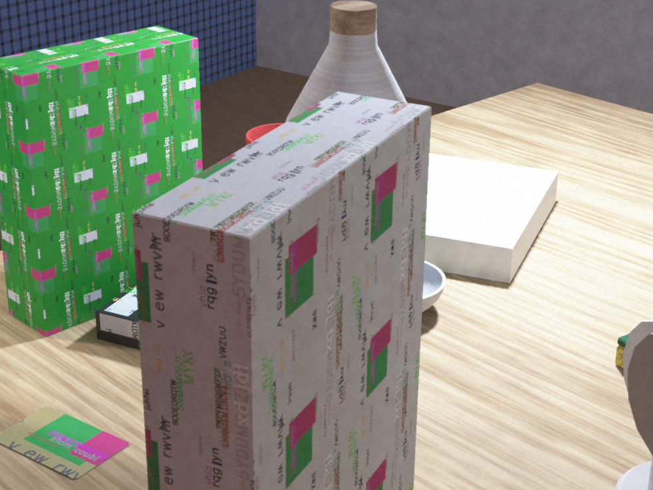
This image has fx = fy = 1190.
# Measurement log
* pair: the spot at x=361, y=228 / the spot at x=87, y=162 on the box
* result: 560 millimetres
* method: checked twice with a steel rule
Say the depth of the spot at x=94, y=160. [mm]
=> The depth is 1284 millimetres.
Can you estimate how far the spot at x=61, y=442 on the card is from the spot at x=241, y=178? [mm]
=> I get 490 millimetres.
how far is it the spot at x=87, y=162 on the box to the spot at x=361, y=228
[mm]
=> I get 560 millimetres.
